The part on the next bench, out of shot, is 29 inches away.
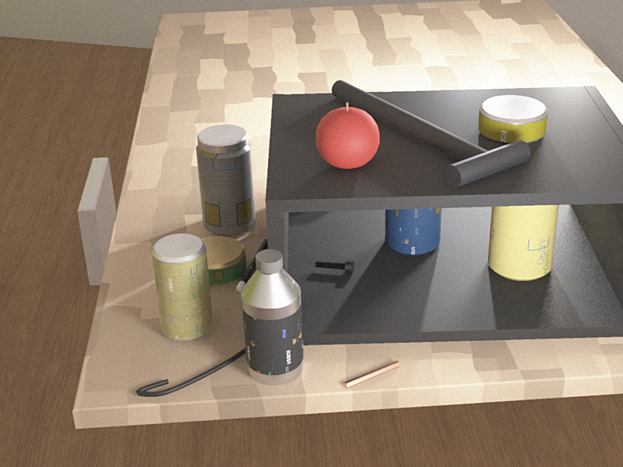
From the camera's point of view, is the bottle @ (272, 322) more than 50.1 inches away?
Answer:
no
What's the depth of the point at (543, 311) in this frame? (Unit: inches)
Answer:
48.4
